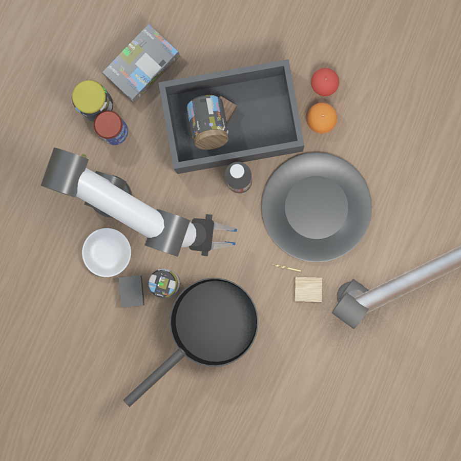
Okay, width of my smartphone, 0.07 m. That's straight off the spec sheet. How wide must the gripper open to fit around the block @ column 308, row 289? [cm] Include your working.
Depth ≈ 295.8 cm
Endpoints: (295, 289), (322, 289)
Size in the image = 322 − 295 = 27 px
Focal length ≈ 1280 px
Actual size = depth × size in the image / focal length = 295.8 × 27 / 1280 = 6.2 cm
